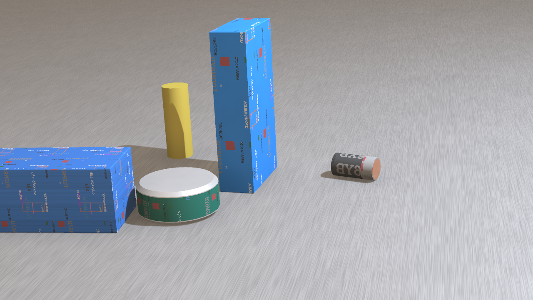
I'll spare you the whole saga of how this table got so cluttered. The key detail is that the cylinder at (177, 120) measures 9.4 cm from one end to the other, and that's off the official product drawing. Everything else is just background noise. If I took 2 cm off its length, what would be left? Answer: Going by the figure you gave, it's 7.4 cm.
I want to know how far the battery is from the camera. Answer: The camera is 94.7 cm from the battery.
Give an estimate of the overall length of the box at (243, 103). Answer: It's 19.3 cm long.
